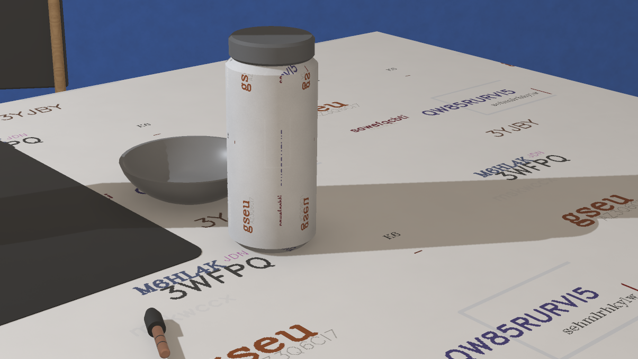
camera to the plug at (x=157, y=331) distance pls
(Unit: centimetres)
about 60.9 cm
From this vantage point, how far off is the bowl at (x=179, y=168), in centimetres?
about 86.9 cm
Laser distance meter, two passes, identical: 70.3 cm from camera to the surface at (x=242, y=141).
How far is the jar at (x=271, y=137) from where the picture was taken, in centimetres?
about 69.6 cm
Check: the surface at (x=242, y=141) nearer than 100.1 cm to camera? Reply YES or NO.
YES
